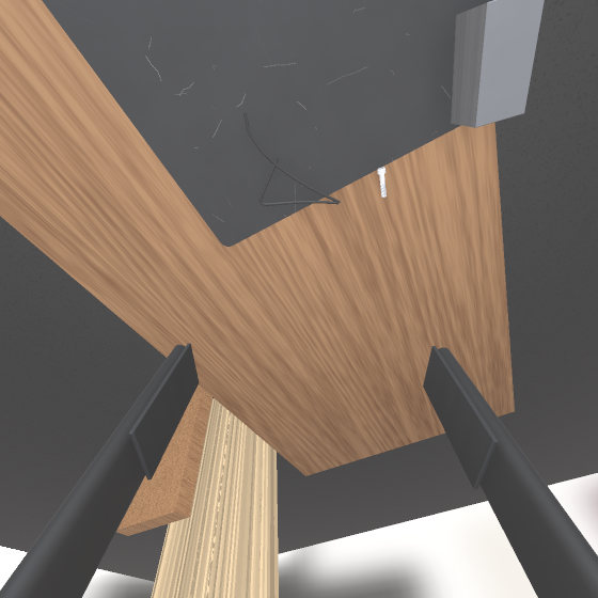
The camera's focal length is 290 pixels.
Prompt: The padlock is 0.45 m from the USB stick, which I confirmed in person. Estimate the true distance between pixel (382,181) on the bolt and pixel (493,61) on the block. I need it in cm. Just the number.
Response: 13.3

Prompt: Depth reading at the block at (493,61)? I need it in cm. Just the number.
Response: 25.1

